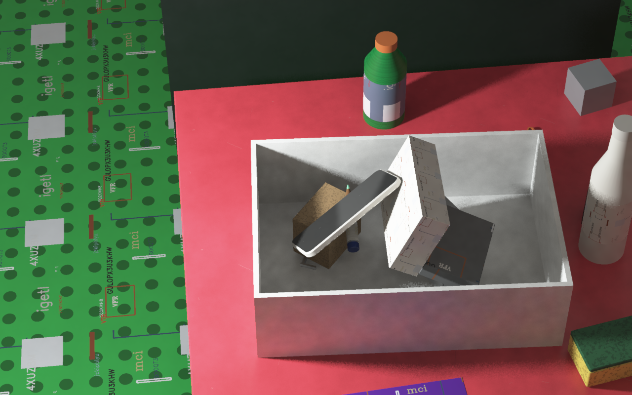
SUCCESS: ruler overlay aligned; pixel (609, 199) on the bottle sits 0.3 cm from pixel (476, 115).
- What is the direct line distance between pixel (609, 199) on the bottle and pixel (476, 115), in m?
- 0.3 cm can't be right. It looks like about 0.3 m.
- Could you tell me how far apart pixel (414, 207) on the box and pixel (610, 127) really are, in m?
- Approximately 0.5 m.
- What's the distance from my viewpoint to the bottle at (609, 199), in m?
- Approximately 1.9 m.
